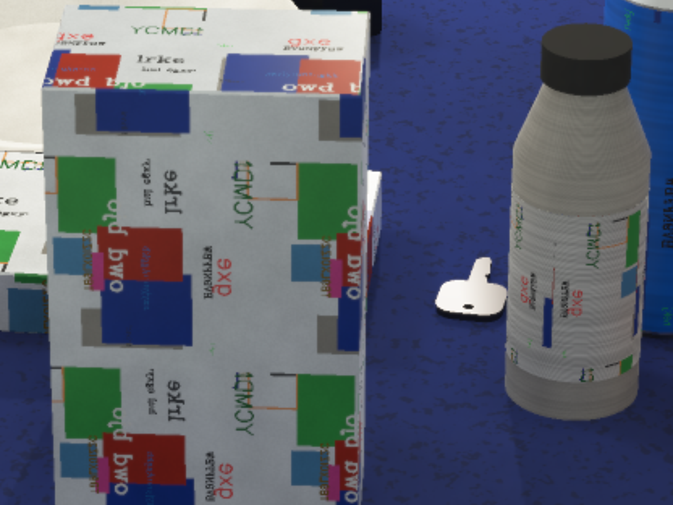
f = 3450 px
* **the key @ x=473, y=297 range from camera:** 126 cm
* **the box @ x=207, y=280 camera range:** 106 cm
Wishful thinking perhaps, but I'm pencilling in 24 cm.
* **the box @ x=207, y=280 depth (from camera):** 106 cm
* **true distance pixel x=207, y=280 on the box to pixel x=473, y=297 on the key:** 22 cm
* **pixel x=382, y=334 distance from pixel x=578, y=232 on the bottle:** 11 cm
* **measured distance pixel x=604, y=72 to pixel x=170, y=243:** 17 cm
